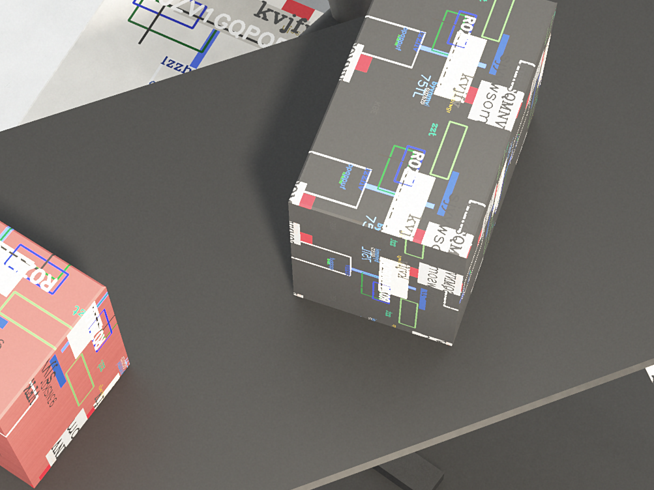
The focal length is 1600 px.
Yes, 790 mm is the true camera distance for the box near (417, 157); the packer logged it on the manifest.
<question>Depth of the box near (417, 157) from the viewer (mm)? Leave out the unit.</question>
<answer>790</answer>
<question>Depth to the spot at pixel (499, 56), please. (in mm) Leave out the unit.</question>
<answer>816</answer>
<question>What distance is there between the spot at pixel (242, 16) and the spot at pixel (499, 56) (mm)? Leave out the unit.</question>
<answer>662</answer>
